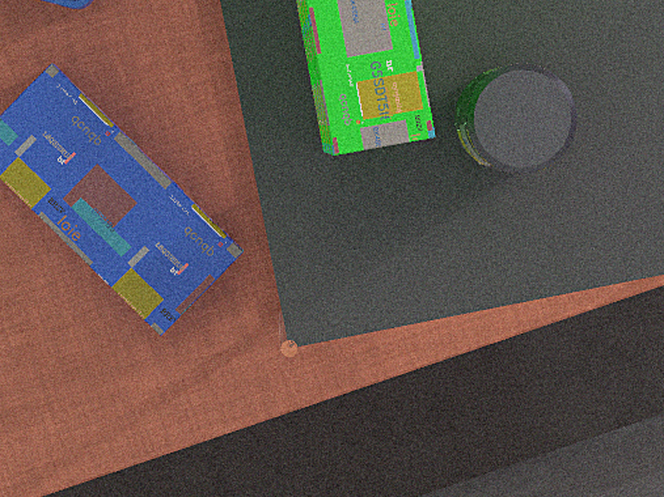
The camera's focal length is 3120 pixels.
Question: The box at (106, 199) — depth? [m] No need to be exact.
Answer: Roughly 2.3 m.

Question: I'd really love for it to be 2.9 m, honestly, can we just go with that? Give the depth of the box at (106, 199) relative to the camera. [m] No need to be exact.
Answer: Roughly 2.3 m from the viewpoint.

